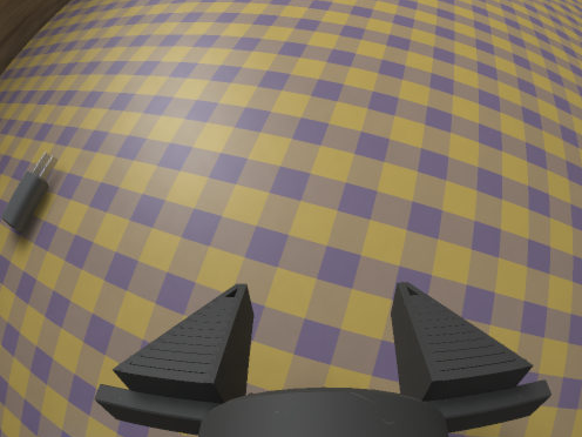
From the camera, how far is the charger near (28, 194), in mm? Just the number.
179
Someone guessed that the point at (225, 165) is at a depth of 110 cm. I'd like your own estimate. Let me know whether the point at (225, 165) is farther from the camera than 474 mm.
nope
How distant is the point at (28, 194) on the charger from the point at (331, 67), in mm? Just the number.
234
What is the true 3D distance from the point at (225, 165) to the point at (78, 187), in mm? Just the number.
110
